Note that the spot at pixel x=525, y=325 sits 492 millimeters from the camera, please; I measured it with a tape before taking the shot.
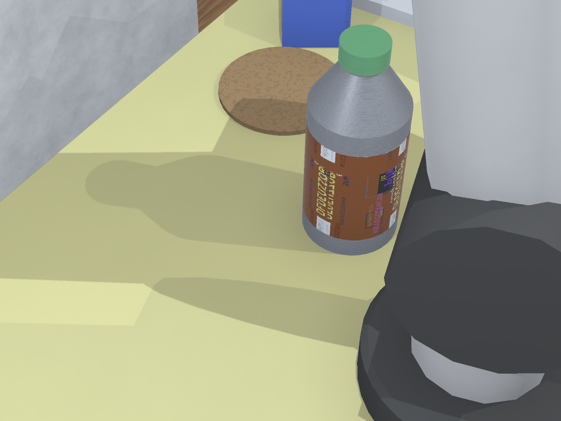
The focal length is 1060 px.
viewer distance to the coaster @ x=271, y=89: 794 millimeters.
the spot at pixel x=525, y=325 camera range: 492 millimeters.
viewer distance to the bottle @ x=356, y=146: 618 millimeters.
